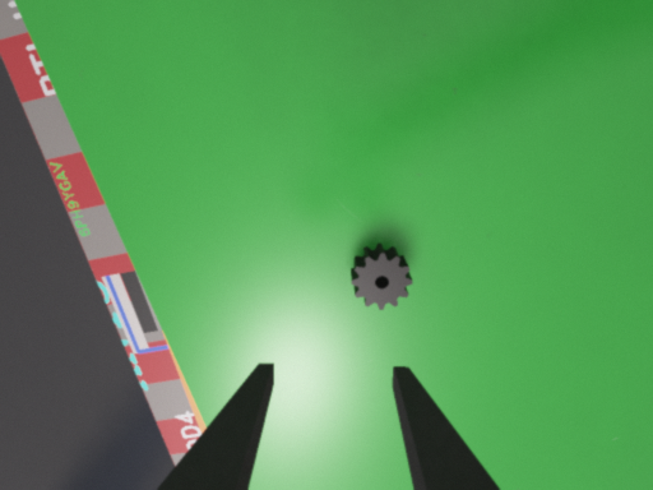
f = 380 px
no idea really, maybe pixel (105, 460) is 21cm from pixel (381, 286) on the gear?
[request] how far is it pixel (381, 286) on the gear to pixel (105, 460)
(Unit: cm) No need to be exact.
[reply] 129
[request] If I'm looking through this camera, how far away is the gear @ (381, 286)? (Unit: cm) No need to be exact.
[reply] 19
